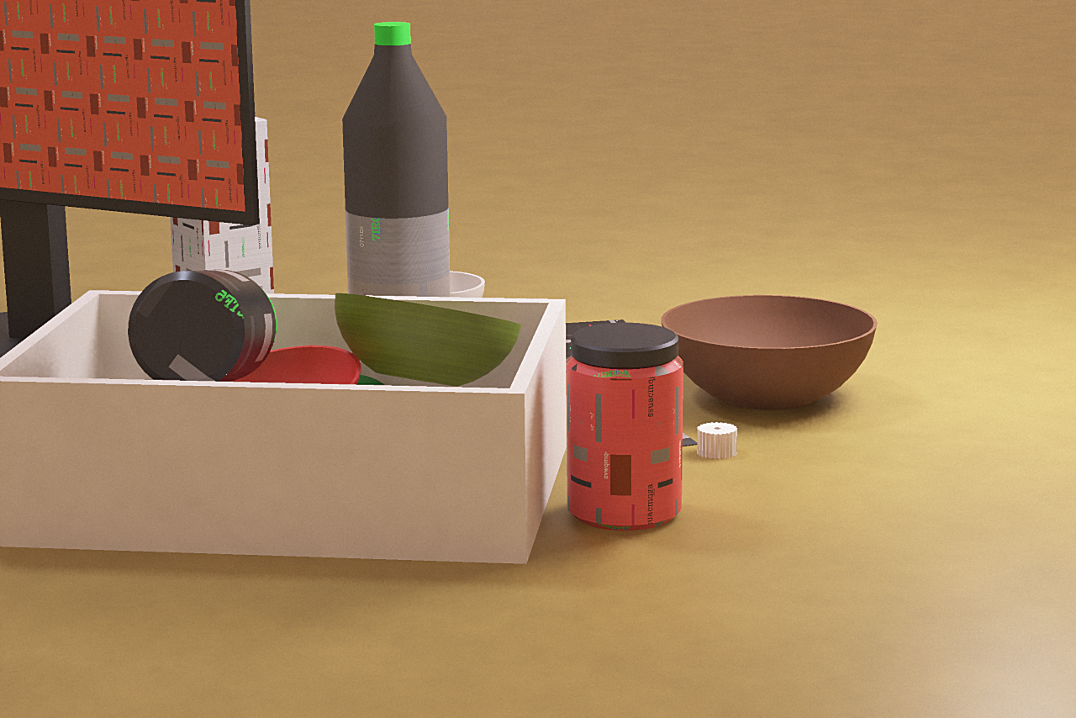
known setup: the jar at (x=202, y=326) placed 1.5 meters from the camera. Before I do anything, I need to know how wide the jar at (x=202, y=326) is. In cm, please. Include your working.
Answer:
Distance ≈ 150.0 cm (given)
Edges: (202, 270), (202, 380)
Size in pixels = 380 - 270 = 110 px
Focal length ≈ 2210 px
Physical size = distance · size in pixels / focal length = 150.0 · 110 / 2210 = 7.5 cm
